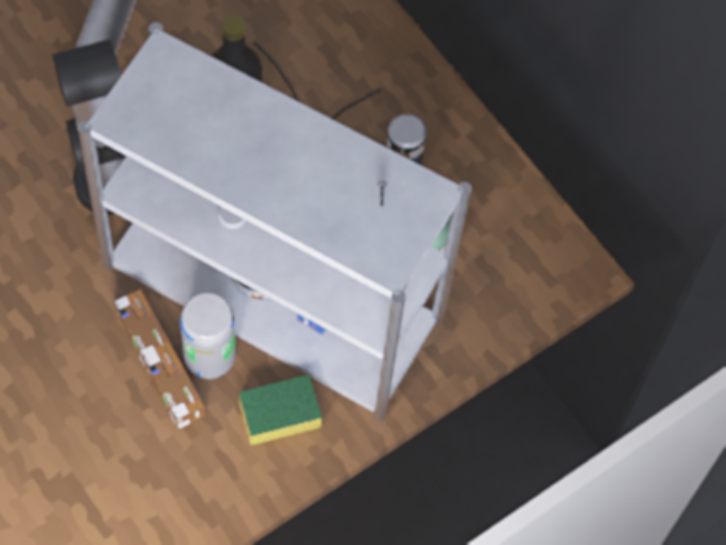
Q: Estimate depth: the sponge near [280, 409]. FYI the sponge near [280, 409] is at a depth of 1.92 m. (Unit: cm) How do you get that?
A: Depth: about 192.0 cm (from the question)
Answer: 192.0 cm
